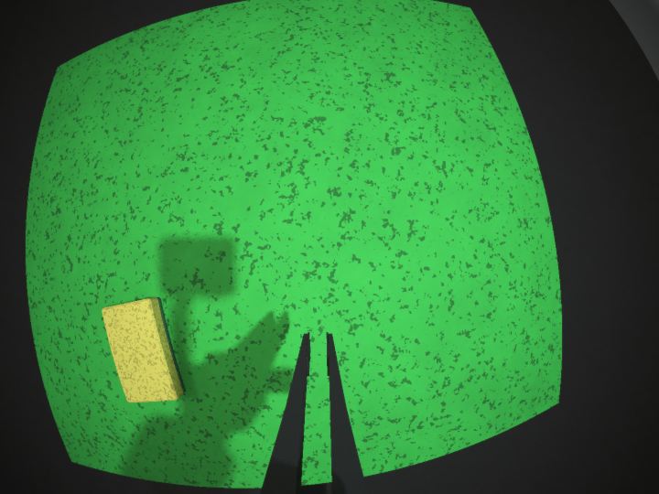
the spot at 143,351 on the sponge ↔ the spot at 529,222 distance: 45.9 centimeters
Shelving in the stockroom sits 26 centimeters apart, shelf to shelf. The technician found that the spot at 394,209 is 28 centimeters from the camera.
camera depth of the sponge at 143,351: 22.5 centimeters
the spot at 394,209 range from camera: 28 centimeters
